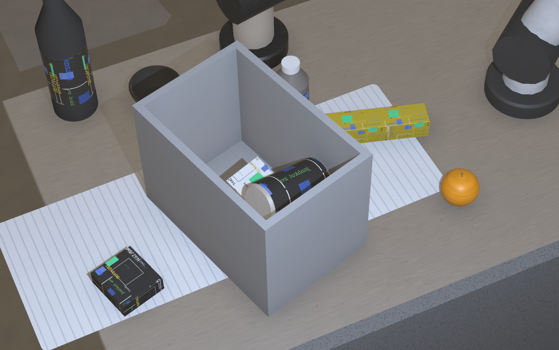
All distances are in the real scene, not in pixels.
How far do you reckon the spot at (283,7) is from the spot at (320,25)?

111 centimetres

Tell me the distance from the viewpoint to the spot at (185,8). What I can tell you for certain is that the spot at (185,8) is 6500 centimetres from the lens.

About 326 centimetres, going by the photo. Is 6500 centimetres a typo?

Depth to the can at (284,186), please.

172 centimetres

